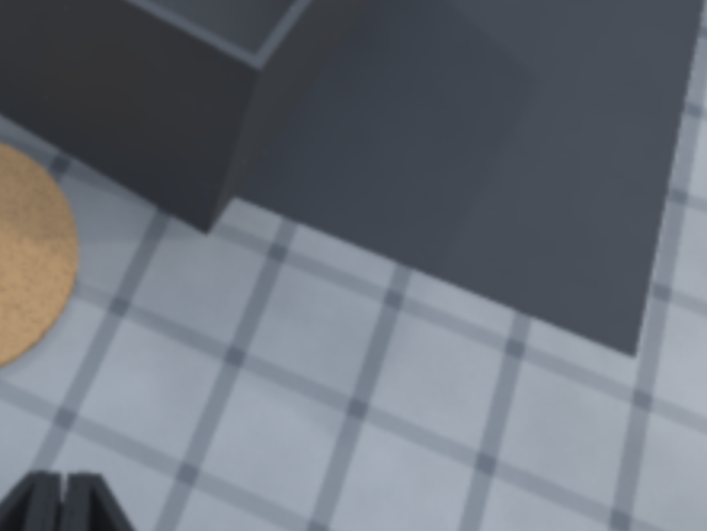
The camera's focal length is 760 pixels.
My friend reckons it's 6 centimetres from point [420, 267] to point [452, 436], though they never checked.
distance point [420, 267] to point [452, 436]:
5.6 centimetres
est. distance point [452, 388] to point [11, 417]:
13.7 centimetres
